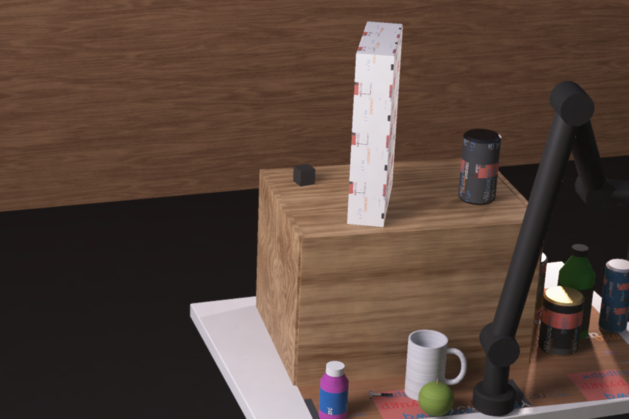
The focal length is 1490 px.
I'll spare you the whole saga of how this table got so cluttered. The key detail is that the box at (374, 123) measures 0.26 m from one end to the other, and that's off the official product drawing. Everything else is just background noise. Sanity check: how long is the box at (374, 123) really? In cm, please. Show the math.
Physical size = 26.0 cm (given)
So the length is 26.0 cm.
